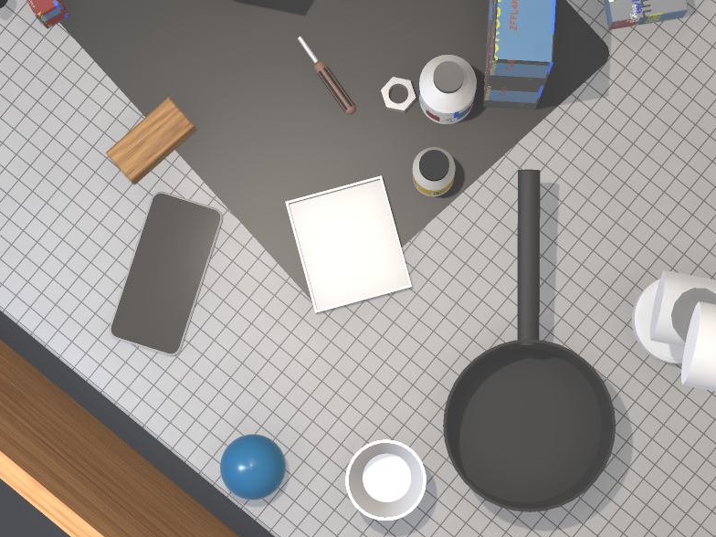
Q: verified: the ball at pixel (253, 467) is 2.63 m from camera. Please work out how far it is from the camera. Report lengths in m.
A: 2.63 m.
